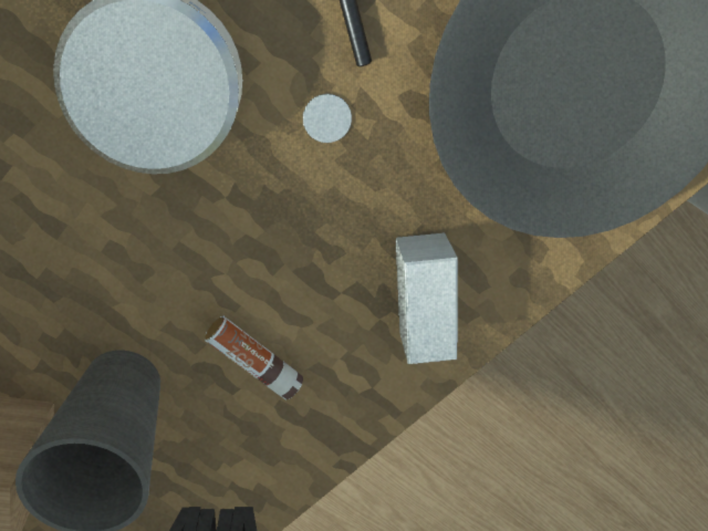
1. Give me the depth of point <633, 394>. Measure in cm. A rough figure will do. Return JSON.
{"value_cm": 145}
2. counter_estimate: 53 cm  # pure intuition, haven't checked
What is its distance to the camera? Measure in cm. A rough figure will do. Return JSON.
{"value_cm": 145}
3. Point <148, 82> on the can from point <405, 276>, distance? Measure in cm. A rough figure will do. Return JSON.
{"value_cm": 16}
